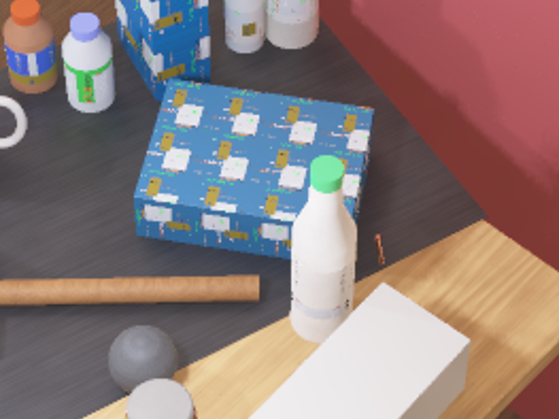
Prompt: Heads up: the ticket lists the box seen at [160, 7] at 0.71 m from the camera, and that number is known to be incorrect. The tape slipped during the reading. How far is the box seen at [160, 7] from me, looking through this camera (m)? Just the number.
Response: 1.95

